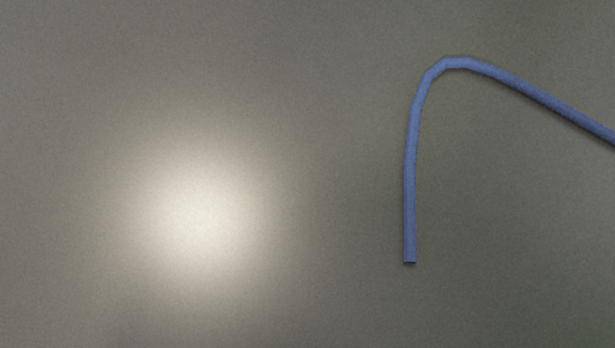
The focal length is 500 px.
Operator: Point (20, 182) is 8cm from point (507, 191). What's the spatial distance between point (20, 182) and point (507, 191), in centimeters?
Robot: 8cm
